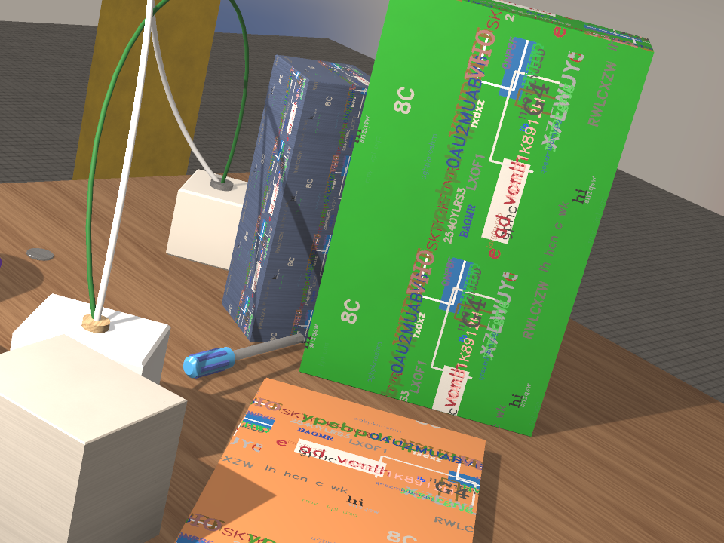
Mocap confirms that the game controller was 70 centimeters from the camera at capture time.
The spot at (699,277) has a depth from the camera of 470.8 centimeters.
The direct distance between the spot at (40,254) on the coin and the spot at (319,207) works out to 25.6 centimeters.
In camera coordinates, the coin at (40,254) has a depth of 109.7 centimeters.
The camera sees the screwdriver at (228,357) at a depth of 97.2 centimeters.
